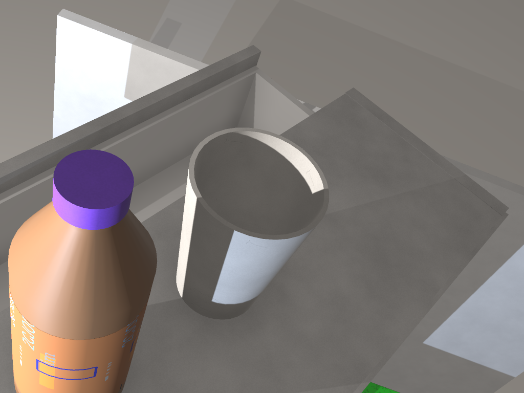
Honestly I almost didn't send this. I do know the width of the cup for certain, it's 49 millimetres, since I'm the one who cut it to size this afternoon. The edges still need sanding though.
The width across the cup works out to 49 millimetres.
